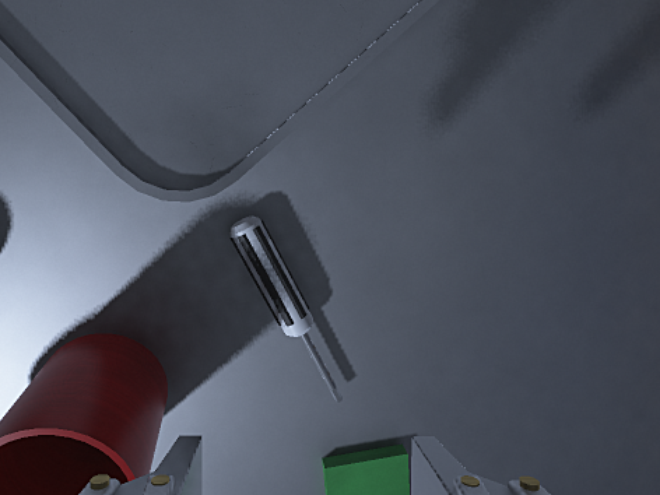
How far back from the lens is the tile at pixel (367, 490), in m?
0.308 metres
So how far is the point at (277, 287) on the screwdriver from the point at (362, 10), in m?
0.153 metres
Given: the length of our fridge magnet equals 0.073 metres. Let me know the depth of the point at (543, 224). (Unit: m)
0.299 metres
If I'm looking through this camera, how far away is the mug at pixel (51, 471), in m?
0.233 metres
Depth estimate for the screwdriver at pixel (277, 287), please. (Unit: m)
0.252 metres
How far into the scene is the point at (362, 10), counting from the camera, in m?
0.242 metres
